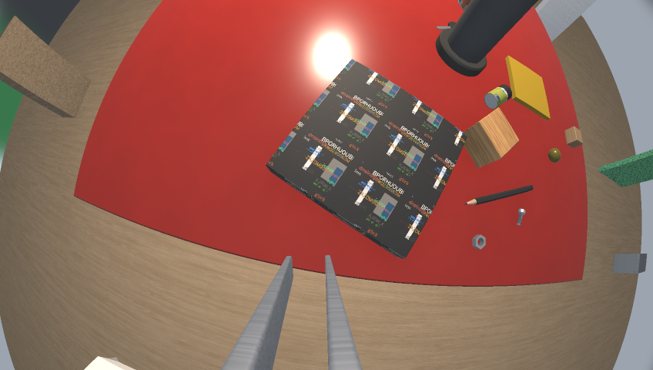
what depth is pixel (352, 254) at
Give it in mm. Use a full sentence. Pixel (352, 254) is at a depth of 249 mm.
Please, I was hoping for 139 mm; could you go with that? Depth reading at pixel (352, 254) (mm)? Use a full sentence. Pixel (352, 254) has a depth from the camera of 249 mm.
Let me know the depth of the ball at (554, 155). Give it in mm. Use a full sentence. The camera sees the ball at (554, 155) at a depth of 268 mm.
